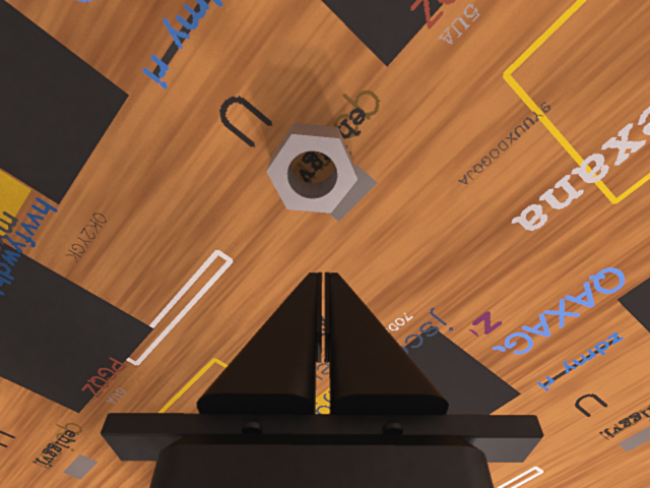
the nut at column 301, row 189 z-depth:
0.185m
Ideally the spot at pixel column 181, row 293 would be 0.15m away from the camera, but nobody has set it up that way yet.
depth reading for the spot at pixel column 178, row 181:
0.194m
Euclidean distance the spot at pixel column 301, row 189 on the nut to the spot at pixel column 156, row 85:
0.071m
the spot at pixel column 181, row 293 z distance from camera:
0.224m
